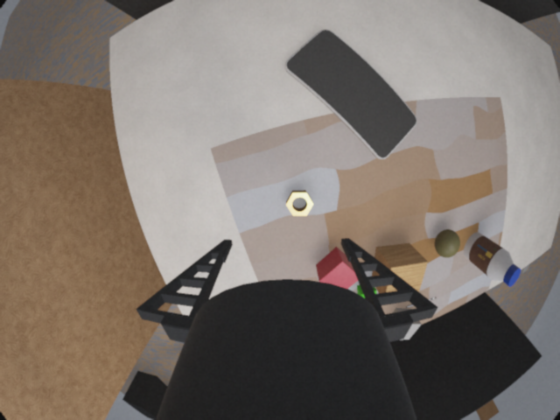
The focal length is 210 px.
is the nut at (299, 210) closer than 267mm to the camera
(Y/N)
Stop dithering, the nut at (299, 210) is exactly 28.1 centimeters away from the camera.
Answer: N
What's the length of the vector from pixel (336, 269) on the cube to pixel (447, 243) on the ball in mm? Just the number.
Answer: 186
